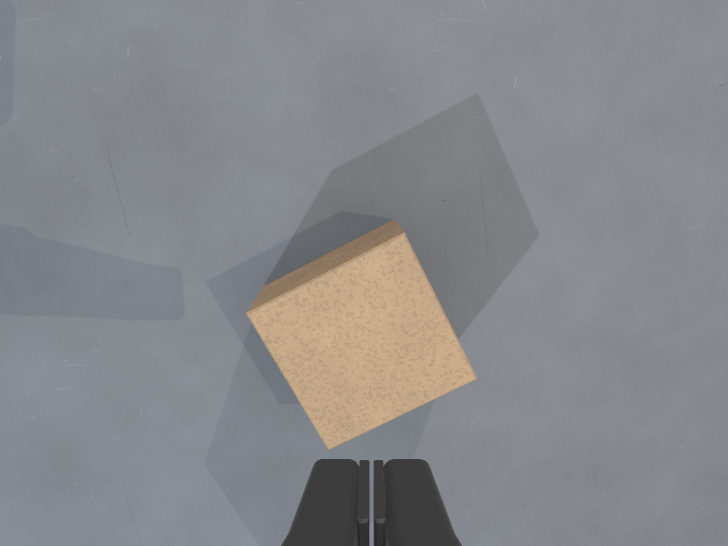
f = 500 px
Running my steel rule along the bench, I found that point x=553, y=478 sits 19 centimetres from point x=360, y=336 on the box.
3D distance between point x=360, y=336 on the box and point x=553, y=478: 19 centimetres
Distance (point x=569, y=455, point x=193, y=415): 25 centimetres
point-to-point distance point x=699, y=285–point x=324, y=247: 23 centimetres
